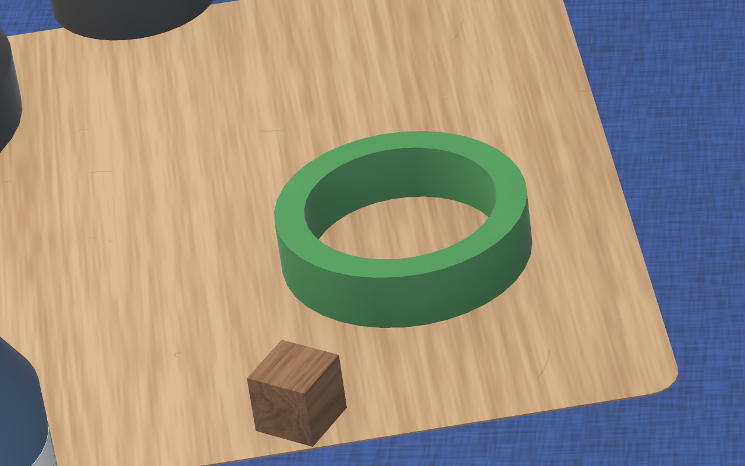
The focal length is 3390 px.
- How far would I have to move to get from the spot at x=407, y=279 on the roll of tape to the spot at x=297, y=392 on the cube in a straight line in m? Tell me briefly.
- Close to 0.08 m.
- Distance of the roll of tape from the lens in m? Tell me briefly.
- Somewhere near 1.29 m.
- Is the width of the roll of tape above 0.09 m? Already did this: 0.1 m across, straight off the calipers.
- Yes
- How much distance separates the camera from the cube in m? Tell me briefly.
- 1.26 m from the camera.
